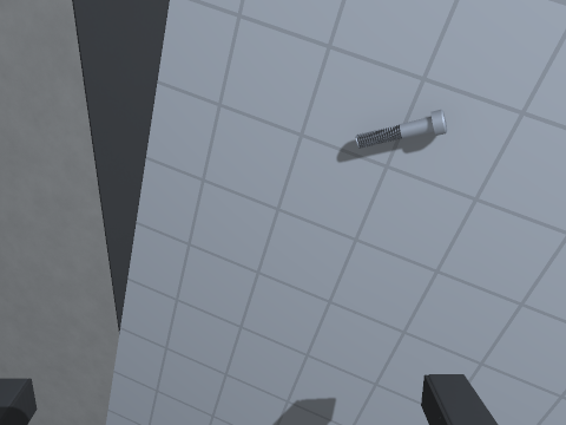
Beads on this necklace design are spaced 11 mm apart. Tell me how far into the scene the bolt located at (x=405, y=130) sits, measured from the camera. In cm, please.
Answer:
Around 13.3 cm
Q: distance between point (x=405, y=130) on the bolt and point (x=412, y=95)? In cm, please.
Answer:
Around 0.9 cm
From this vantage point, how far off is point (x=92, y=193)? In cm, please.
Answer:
Around 115.2 cm
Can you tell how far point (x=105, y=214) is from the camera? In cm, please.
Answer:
Around 17.9 cm
